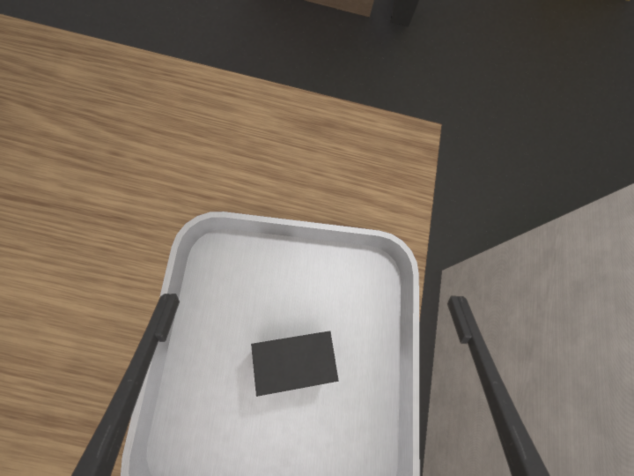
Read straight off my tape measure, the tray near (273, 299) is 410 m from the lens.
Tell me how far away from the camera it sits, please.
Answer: That 410 m doesn't fit this picture. I'd estimate 409 mm.
